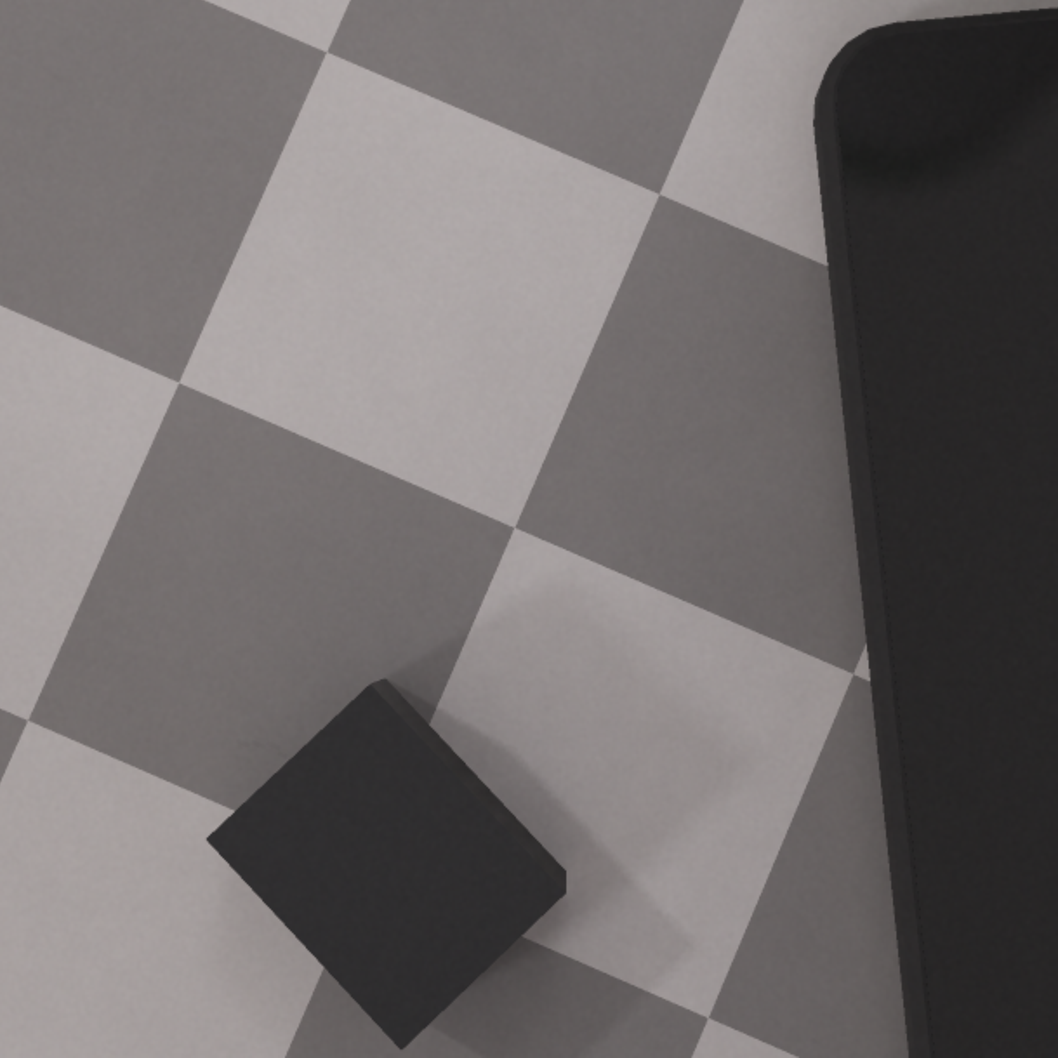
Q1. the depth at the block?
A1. Depth: 0.209 meters.

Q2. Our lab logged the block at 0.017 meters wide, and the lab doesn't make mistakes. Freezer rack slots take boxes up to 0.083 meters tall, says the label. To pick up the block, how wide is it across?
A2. Using the given value, 0.017 meters.

